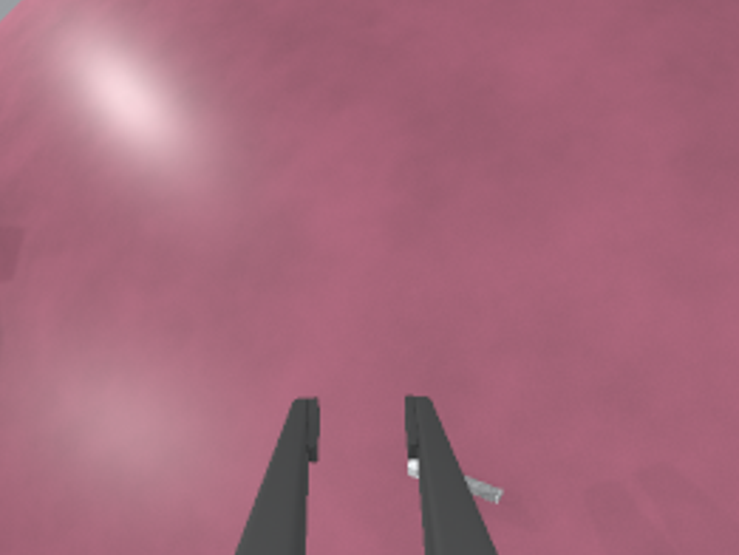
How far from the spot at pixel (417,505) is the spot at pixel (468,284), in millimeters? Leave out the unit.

78

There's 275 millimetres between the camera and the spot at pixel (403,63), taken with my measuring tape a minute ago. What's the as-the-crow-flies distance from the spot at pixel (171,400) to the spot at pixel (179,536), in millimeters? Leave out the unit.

55

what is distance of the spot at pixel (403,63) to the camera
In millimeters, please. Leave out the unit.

275

